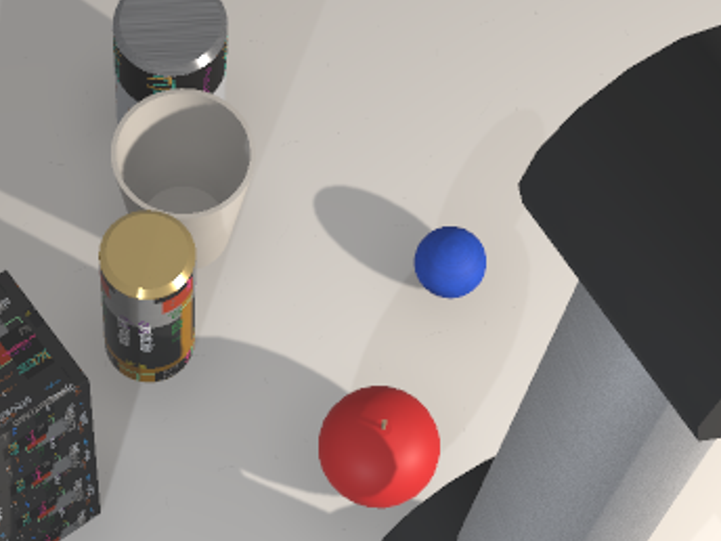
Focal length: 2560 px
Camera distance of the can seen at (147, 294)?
138.1 cm
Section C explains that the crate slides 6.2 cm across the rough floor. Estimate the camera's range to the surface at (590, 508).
111.5 cm
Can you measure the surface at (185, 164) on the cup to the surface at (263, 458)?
18.4 cm
